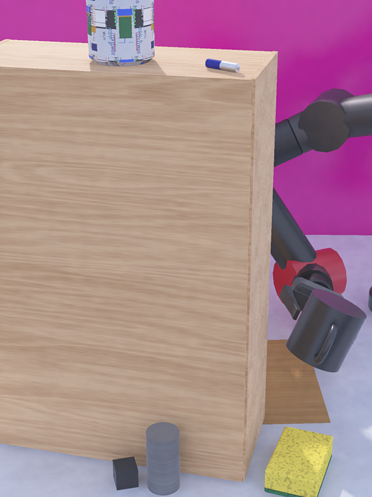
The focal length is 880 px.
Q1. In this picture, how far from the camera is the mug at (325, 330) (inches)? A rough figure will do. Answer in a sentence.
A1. The depth of the mug at (325, 330) is 48 in.

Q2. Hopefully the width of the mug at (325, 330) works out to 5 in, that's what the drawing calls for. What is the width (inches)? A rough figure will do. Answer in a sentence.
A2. The width of the mug at (325, 330) is 3 in.

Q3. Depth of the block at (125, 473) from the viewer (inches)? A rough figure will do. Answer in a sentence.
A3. The depth of the block at (125, 473) is 46 in.

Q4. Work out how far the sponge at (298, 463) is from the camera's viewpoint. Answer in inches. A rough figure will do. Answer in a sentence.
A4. The camera is separated from the sponge at (298, 463) by 46 in.

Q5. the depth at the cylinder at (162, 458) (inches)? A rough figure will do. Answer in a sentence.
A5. Seen from the camera, the cylinder at (162, 458) lies at a depth of 45 in.

